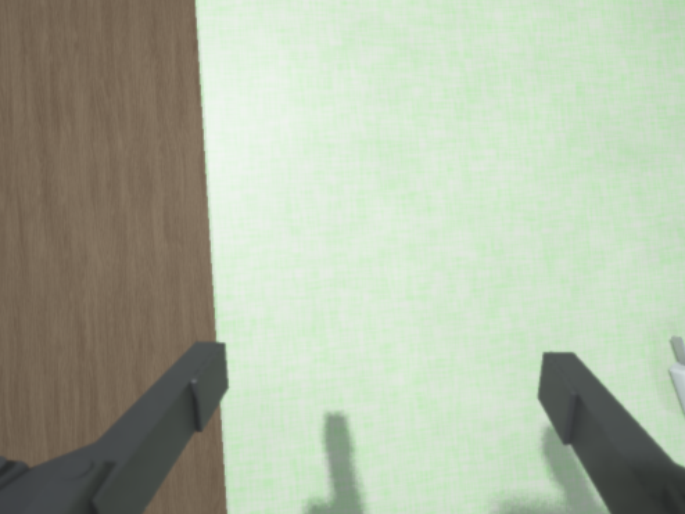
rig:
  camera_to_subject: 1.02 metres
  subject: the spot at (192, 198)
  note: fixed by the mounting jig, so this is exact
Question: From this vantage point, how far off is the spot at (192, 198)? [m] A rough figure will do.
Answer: 1.02 metres

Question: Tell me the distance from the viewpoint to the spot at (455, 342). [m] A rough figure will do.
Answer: 0.25 metres

